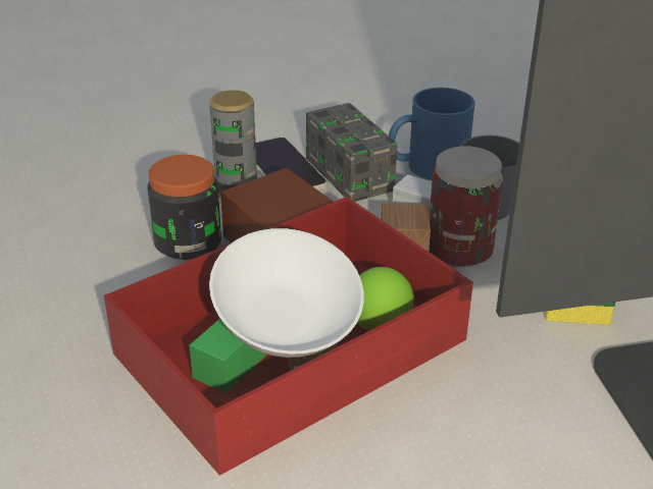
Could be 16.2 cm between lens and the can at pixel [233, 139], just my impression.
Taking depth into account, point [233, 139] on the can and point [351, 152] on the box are 14.4 cm apart.
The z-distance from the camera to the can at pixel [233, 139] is 113.5 cm.
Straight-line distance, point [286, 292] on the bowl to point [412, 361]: 14.3 cm.
